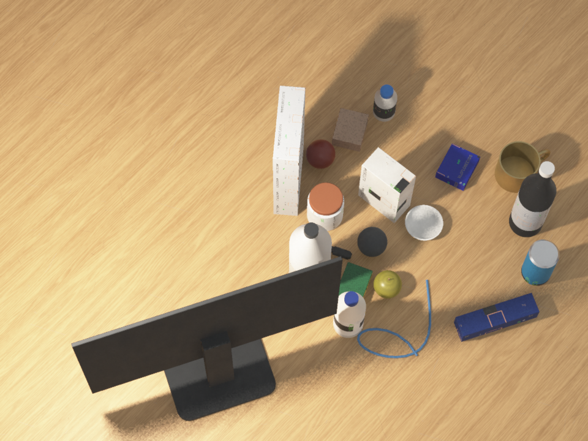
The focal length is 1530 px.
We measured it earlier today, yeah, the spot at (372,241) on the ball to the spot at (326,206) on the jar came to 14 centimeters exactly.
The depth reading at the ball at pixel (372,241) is 366 centimeters.
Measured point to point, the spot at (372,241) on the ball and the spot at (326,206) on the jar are 14 centimeters apart.
